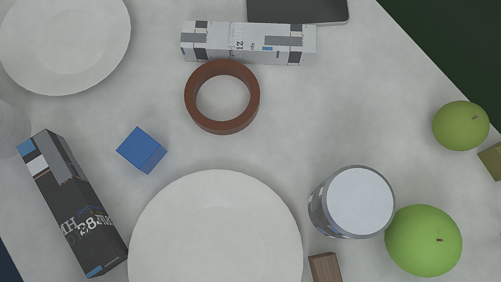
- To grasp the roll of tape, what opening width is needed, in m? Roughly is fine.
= 0.1
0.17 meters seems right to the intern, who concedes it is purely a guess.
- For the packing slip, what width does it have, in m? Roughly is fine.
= 0.1
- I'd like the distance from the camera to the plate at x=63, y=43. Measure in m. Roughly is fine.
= 0.53
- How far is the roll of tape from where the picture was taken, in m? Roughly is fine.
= 0.51
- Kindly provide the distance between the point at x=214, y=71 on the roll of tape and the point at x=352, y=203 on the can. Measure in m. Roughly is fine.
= 0.26
